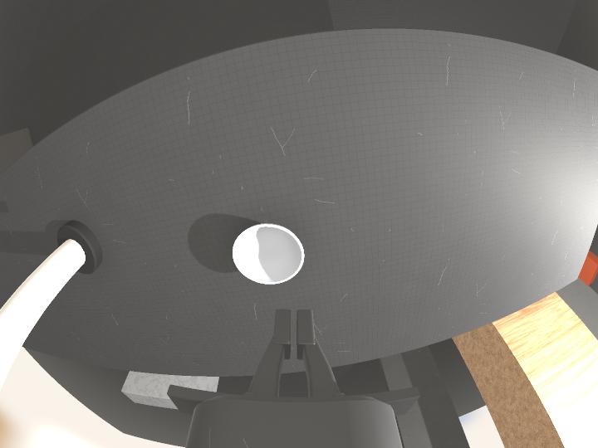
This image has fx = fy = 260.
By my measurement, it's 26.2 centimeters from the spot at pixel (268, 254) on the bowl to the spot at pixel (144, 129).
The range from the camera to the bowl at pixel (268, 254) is 39.2 centimeters.
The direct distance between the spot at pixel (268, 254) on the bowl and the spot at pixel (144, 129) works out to 26.2 centimeters.
